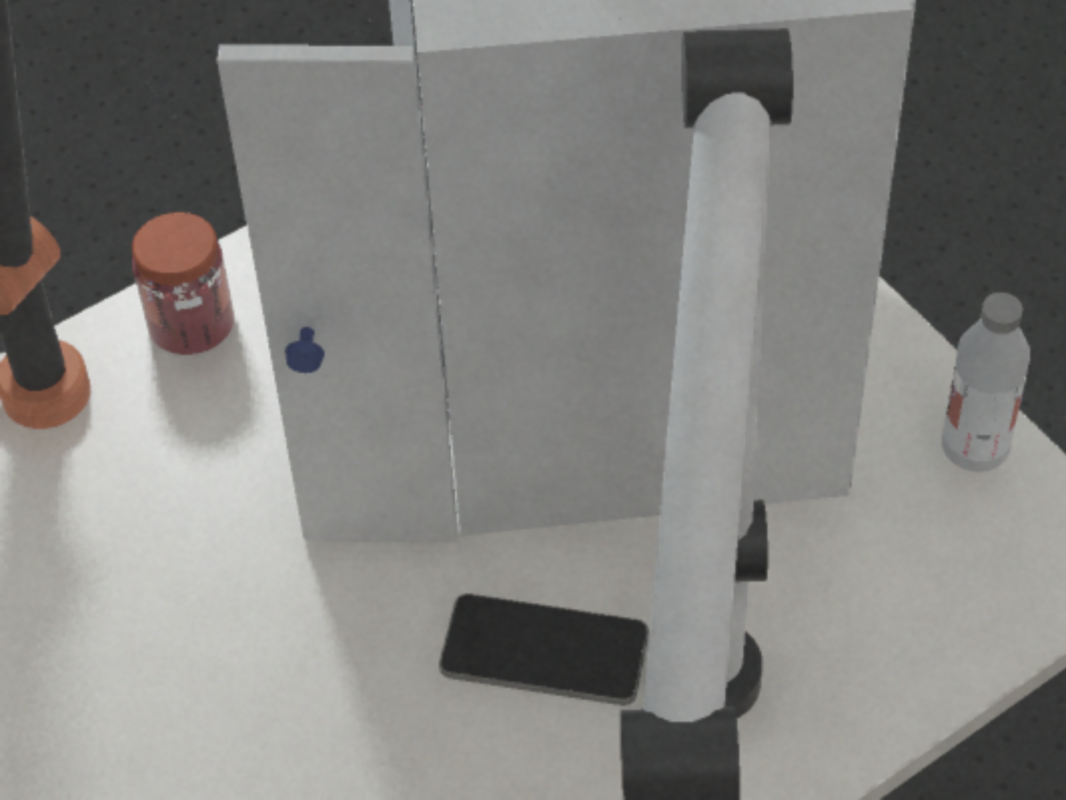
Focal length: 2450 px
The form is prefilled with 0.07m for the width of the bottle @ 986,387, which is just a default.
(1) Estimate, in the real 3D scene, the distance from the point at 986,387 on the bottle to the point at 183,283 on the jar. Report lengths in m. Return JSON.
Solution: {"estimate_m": 0.64}
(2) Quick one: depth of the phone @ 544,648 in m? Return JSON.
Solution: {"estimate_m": 1.86}
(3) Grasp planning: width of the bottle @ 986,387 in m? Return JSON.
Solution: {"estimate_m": 0.06}
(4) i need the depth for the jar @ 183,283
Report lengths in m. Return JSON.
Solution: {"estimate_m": 1.96}
